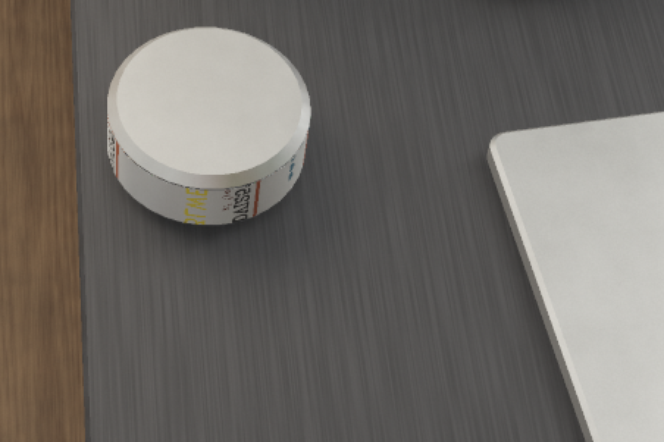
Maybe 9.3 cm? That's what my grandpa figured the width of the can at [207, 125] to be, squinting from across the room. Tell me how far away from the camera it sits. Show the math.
Actual size: about 8.2 cm
Opposite edges: (107, 127), (307, 127)
Apparent size = 307 - 107 = 200 px
Focal length: about 1770 px
Distance = focal length * actual size / apparent size = 1770 * 8.2 / 200 = 72.6 cm
